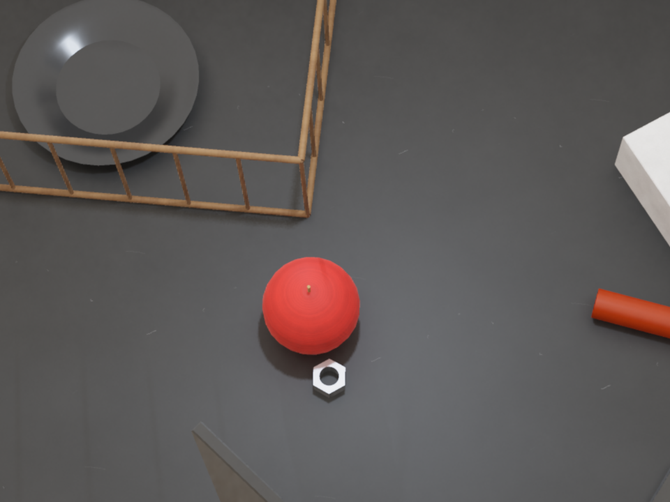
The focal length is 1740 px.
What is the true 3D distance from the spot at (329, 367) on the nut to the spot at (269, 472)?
About 0.1 m

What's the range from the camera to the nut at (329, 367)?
About 1.43 m

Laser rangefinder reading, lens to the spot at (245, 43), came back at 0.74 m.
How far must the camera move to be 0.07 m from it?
0.67 m

